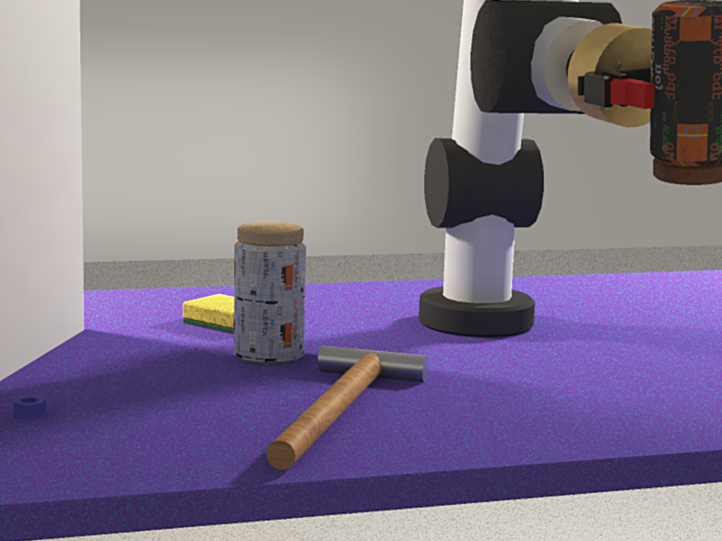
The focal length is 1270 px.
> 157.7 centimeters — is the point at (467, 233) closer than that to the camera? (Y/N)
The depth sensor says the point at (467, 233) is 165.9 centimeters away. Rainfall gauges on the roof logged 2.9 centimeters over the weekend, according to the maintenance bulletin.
N
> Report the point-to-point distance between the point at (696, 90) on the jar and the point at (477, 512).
The vector from the point at (696, 90) on the jar to the point at (477, 512) has a length of 244.1 centimeters.
